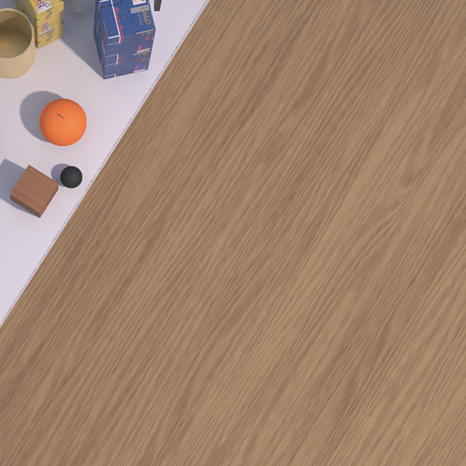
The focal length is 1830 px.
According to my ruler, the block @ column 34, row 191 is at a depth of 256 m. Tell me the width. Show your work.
256 m can't be right, so I'll go by the picture.
Distance from the camera ≈ 256.2 cm
Opposite edges: (18, 181), (50, 201)
Size in pixels = √((50 - 18)² + (201 - 181)²) = 38 px
Actual size = distance from the camera · size in pixels / focal length = 256.2 · 38 / 1830 = 5.3 cm
